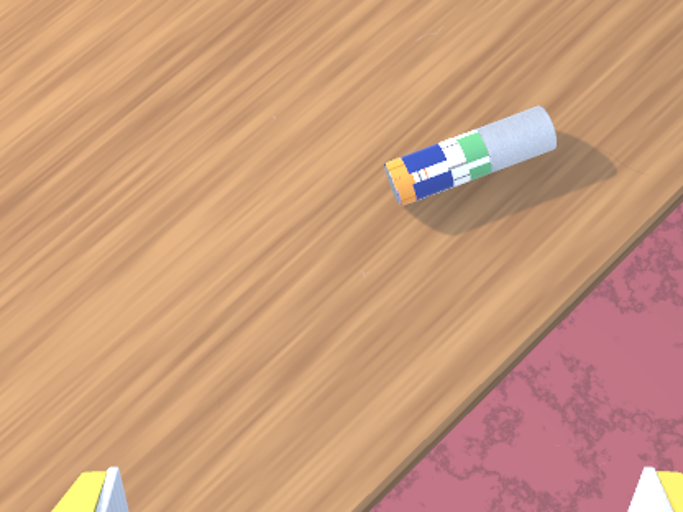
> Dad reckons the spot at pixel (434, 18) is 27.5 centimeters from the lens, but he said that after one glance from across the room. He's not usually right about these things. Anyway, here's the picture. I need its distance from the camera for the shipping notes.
32.5 centimeters.
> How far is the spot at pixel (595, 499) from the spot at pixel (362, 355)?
65.5 centimeters.
